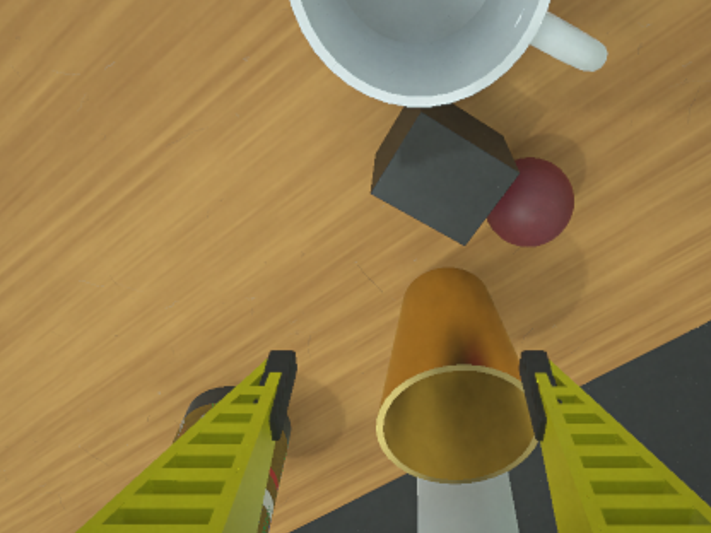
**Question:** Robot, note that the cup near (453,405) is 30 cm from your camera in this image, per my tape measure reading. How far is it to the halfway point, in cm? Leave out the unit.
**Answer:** 15

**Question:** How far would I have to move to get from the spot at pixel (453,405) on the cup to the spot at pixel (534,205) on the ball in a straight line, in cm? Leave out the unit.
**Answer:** 11.5

